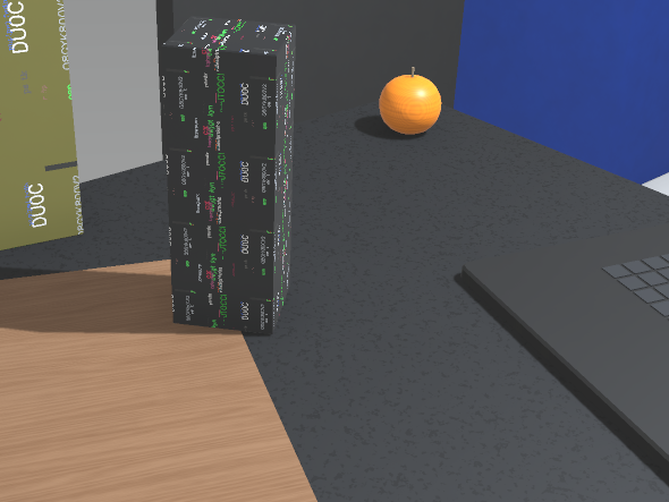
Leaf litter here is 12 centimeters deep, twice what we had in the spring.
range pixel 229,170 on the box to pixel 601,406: 28 centimeters
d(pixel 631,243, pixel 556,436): 26 centimeters
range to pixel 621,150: 243 centimeters
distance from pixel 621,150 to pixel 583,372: 188 centimeters
